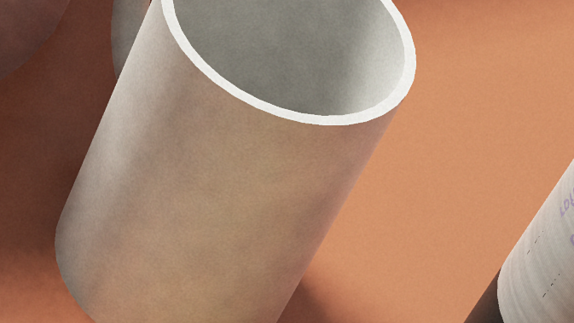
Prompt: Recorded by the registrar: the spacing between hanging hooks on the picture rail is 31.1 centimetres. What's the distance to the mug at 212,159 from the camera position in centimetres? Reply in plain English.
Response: Maybe 47.4 centimetres.

